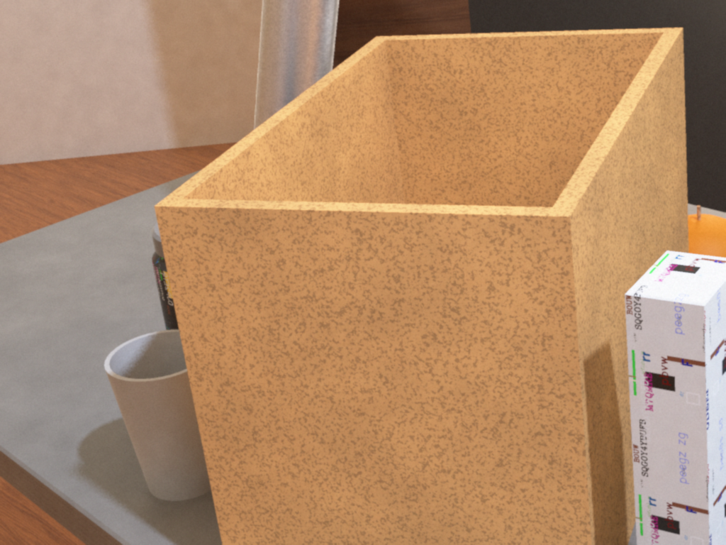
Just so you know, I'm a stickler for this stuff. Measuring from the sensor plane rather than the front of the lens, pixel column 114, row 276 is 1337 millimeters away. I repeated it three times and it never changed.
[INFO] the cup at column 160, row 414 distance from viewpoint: 901 millimeters
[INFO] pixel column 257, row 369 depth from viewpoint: 760 millimeters
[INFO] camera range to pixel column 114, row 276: 1337 millimeters
